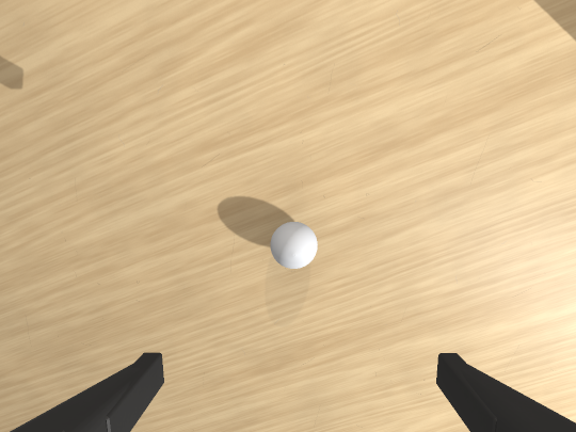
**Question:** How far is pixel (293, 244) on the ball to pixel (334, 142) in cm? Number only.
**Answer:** 9

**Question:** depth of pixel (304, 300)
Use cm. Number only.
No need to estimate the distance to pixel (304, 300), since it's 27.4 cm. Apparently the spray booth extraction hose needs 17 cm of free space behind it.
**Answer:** 27.4

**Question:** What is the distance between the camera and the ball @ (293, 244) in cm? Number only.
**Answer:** 21.6

